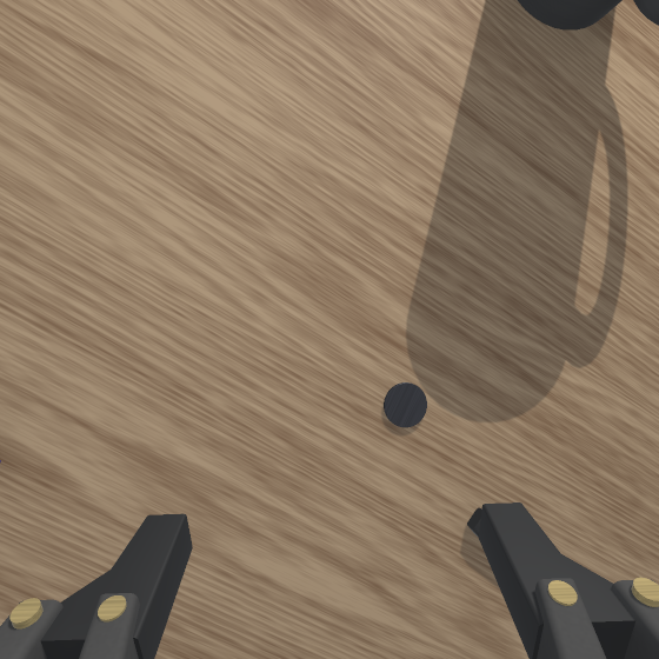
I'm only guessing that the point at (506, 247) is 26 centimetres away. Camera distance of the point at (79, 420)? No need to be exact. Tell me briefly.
The depth of the point at (79, 420) is 17 centimetres.

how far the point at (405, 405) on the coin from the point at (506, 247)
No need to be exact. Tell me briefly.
Straight-line distance, the point at (405, 405) on the coin to the point at (506, 247): 9 centimetres.

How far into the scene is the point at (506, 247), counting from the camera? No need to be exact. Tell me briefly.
The z-distance from the camera to the point at (506, 247) is 21 centimetres.

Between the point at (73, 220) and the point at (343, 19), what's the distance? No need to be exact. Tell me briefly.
A string stretched from the point at (73, 220) to the point at (343, 19) would measure 15 centimetres.

